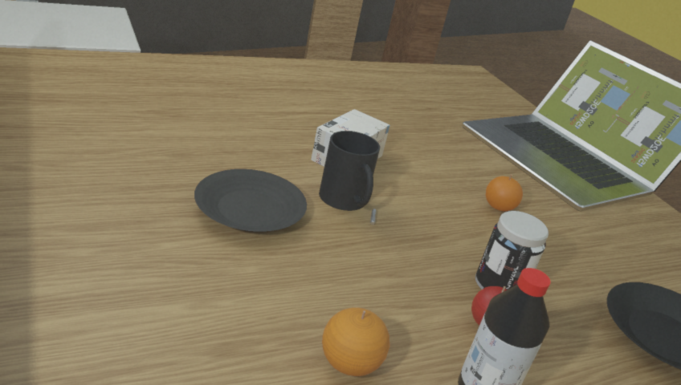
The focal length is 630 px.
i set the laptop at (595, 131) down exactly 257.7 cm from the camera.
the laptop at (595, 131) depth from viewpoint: 257.7 cm.
